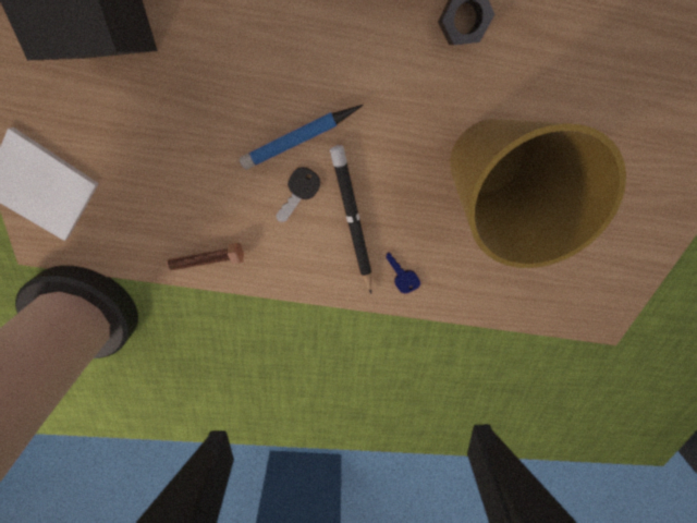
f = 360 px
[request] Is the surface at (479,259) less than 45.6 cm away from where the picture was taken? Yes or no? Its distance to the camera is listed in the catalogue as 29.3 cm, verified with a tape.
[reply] Yes.
